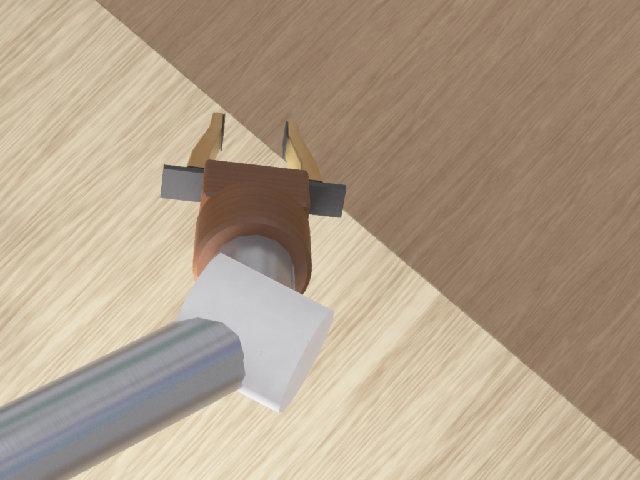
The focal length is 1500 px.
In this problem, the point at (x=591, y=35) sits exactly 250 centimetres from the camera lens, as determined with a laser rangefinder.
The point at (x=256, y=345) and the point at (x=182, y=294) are 59 centimetres apart.
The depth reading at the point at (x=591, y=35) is 250 centimetres.
